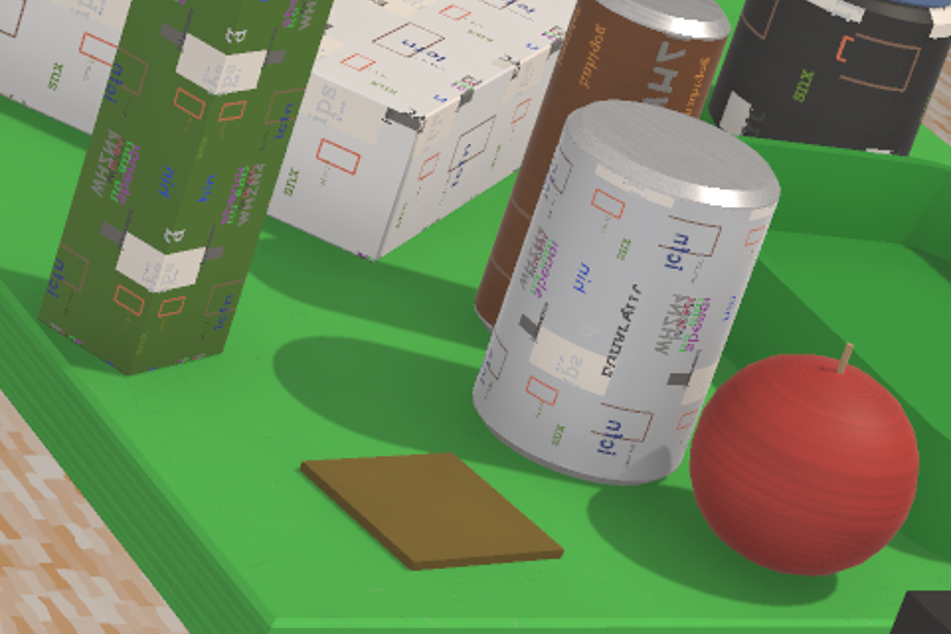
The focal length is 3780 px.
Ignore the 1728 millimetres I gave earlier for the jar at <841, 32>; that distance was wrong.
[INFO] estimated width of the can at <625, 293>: 72 millimetres
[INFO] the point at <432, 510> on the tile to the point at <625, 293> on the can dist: 98 millimetres
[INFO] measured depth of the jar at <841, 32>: 1565 millimetres
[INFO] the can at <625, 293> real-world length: 126 millimetres
